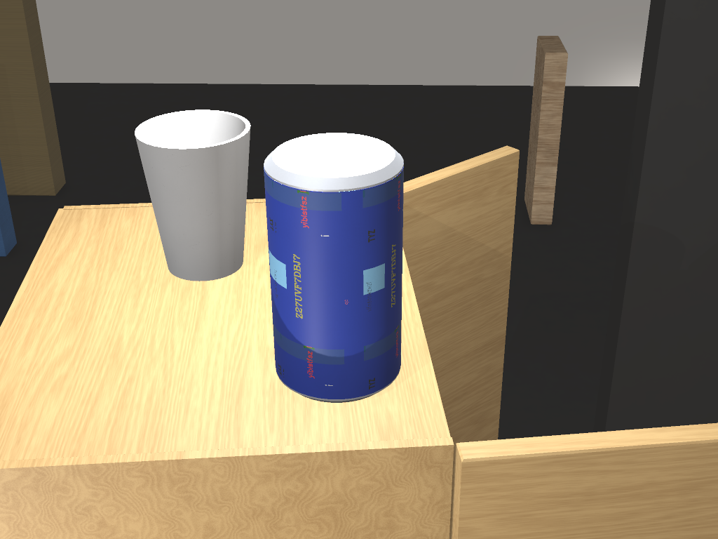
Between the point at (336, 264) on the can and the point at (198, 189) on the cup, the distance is 15.1 centimetres.
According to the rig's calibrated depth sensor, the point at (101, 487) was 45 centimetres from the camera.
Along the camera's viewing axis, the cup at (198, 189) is 56.2 centimetres out.
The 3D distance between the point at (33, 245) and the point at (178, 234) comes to 311.3 centimetres.
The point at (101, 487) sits 45 centimetres from the camera.
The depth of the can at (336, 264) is 44.2 centimetres.
